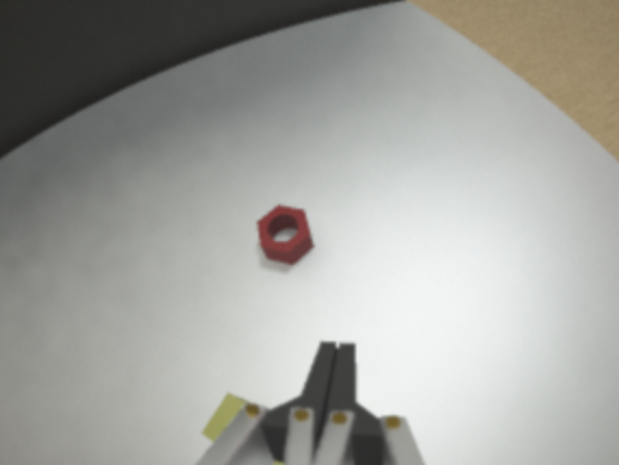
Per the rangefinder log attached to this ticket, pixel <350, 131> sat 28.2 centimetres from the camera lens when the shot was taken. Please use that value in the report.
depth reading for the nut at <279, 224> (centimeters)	23.5
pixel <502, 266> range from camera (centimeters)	20.1
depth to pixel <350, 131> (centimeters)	28.2
